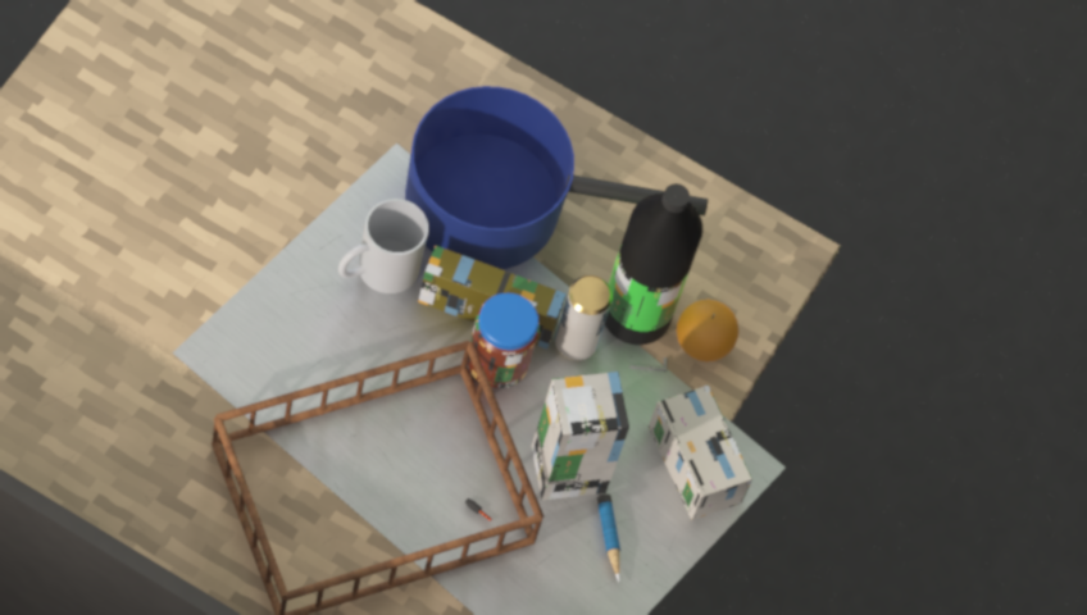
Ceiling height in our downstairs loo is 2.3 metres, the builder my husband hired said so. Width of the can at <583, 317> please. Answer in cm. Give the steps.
Distance: about 442.4 cm
Edge pixels: (563, 311), (603, 324)
Size in pixels = sqrt((603 - 563)^2 + (324 - 311)^2) = 42 px
Focal length: about 3700 px
True size = distance * size in pixels / focal length = 442.4 * 42 / 3700 = 5.0 cm
